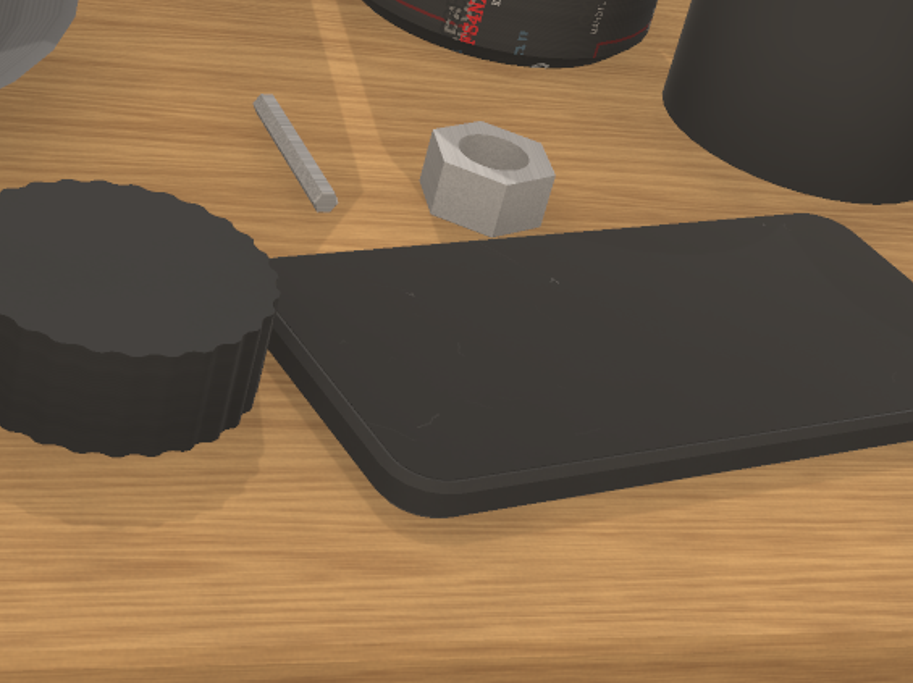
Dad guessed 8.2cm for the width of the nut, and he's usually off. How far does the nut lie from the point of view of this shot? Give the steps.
Real size ≈ 2.8 cm
Edges: (426, 159), (547, 199)
Size in pixels = sqrt((547 - 426)^2 + (199 - 159)^2) = 127 px
Focal length ≈ 2150 px
Distance = focal length * real size / size in pixels = 2150 * 2.8 / 127 = 47.4 cm
